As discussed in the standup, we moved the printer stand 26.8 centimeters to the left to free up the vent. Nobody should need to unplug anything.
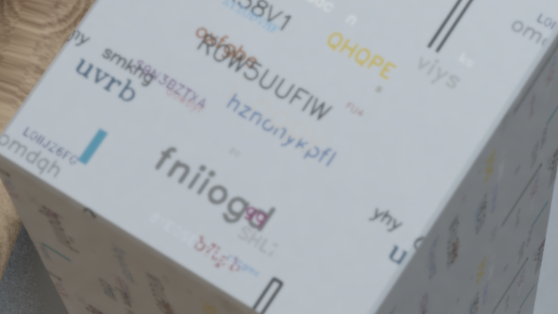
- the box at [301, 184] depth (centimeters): 37.2
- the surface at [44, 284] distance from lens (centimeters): 58
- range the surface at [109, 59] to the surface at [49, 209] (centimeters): 2.7
